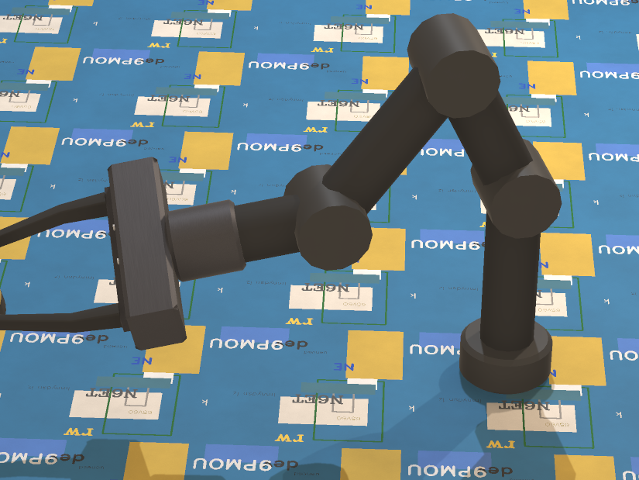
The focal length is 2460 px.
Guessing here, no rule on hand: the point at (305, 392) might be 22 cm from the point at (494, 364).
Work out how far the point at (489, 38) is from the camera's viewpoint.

approx. 262 cm

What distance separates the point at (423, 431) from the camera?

approx. 201 cm

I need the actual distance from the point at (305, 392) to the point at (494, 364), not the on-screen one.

approx. 16 cm

